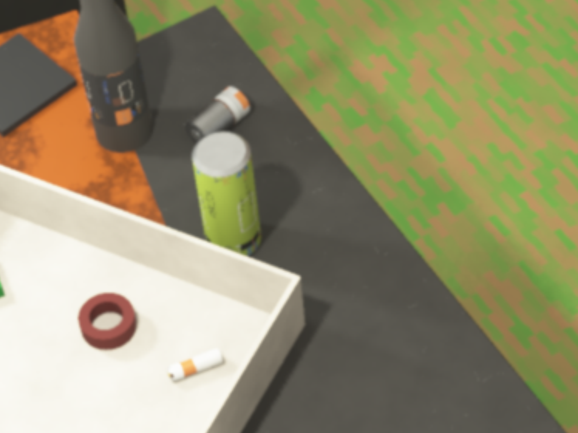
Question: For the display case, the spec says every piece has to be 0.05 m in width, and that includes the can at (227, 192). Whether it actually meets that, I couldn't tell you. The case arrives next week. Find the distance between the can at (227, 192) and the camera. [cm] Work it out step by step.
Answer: Physical size: about 5.0 cm
Endpoints: (200, 199), (253, 191)
Size in pixels = sqrt((253 - 200)^2 + (199 - 191)^2) = 54 px
Focal length: about 1730 px
Distance from the camera = focal length * physical size / size in pixels = 1730 * 5.0 / 54 = 160.2 cm
